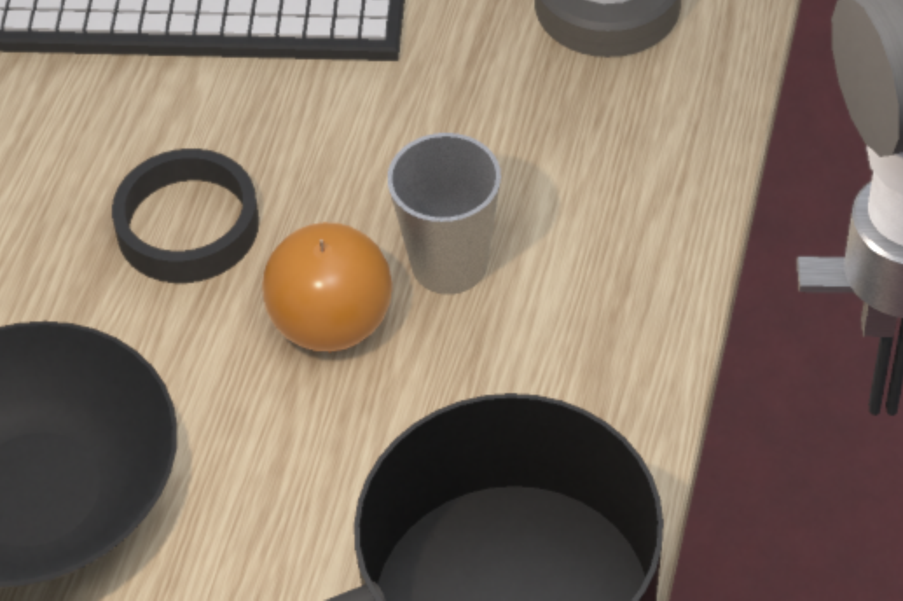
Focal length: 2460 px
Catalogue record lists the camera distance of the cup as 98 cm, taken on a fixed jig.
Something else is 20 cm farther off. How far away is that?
118 cm.
